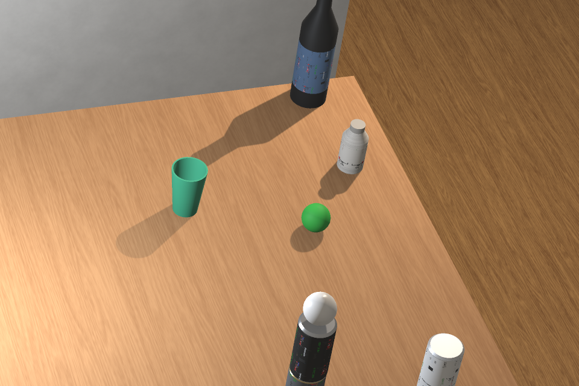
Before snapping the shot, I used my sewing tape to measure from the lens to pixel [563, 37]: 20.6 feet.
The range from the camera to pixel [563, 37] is 20.6 feet.
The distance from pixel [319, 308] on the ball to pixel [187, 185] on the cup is 2 feet.
